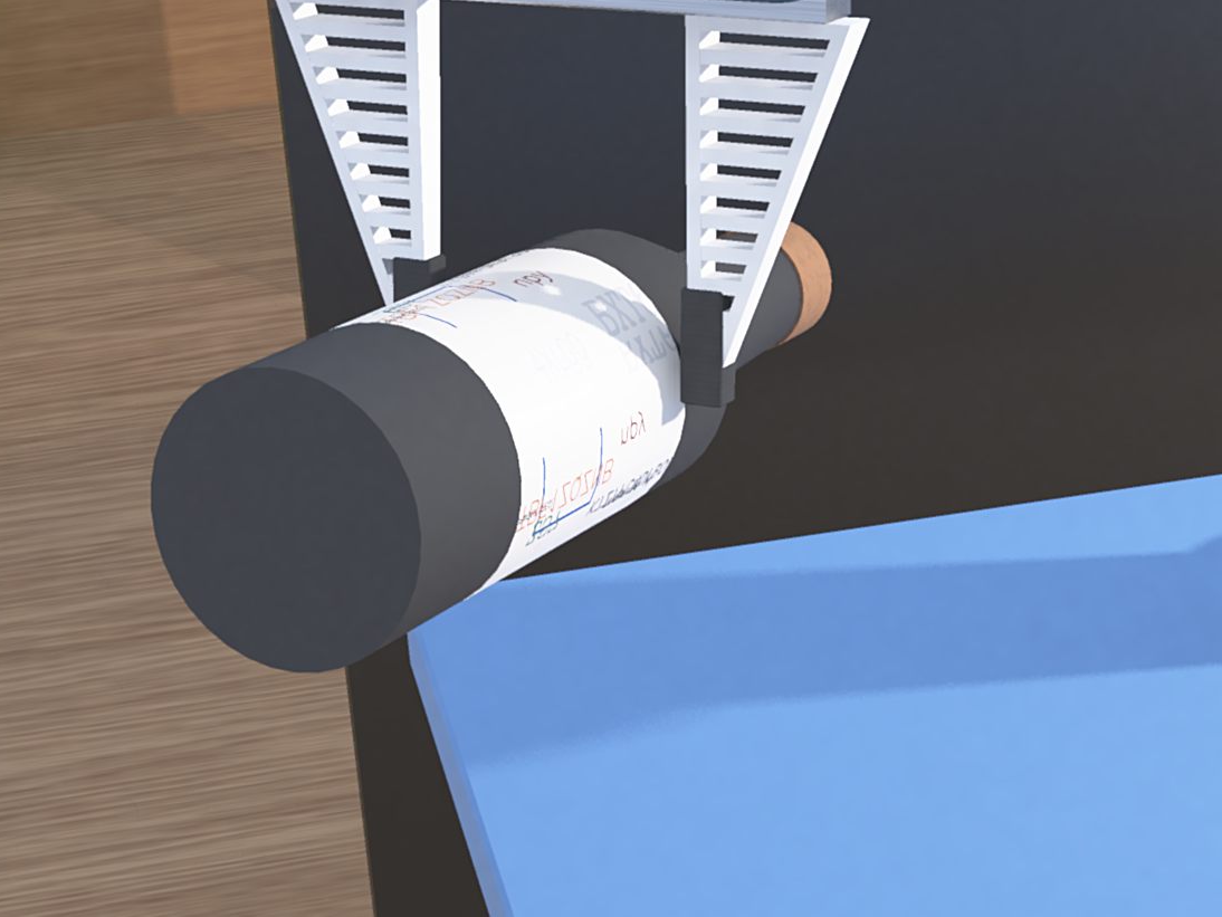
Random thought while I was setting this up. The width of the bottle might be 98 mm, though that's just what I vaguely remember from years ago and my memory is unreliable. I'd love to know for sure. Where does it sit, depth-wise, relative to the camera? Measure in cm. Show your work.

Physical size ≈ 5.9 cm
Endpoints: (383, 307), (497, 580)
Size in pixels = sqrt((497 - 383)^2 + (580 - 307)^2) = 296 px
Focal length ≈ 3460 px
Distance = focal length * physical size / size in pixels = 3460 * 5.9 / 296 = 69.0 cm
